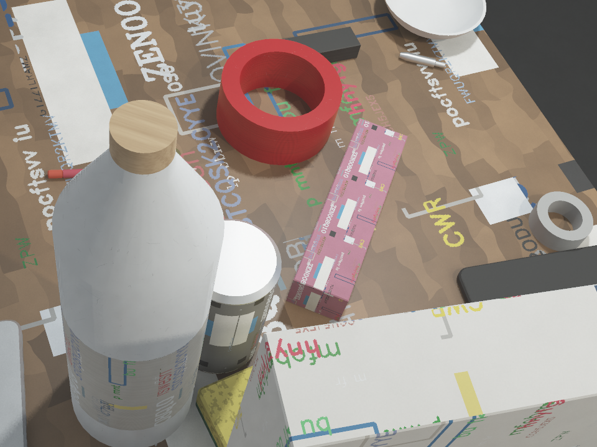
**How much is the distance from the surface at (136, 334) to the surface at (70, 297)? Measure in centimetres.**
roughly 4cm

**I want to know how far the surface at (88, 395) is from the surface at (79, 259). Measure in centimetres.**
roughly 16.2cm

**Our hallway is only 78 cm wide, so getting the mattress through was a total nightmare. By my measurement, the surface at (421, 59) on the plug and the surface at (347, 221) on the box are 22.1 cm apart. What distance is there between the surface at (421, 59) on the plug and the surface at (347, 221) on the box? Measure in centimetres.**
22.1cm

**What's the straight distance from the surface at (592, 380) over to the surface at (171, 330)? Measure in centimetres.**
roughly 19.9cm

